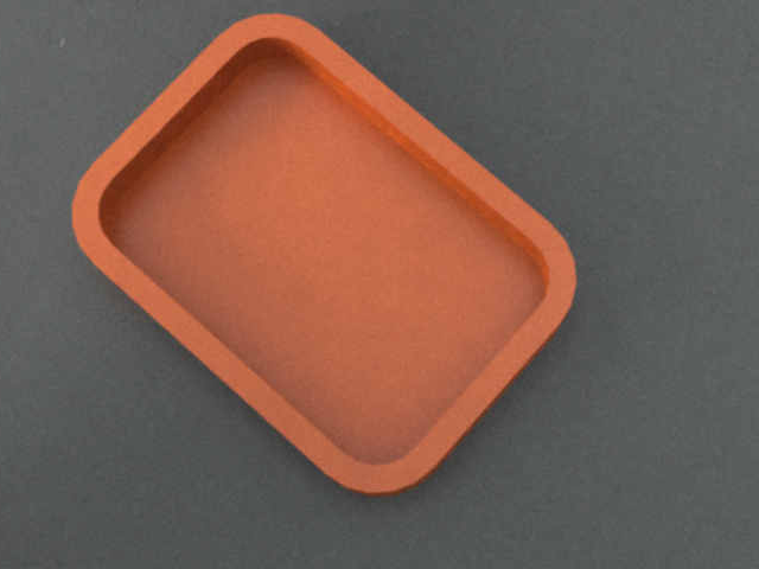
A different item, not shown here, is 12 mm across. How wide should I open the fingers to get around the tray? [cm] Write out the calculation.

Depth ~ 34.2 cm
Opposite edges: (214, 371), (435, 128)
Apparent span = sqrt((435 - 214)**2 + (371 - 128)**2) = 328 px
Focal length ~ 1290 px
True span = depth * apparent span / focal length = 34.2 * 328 / 1290 = 8.7 cm
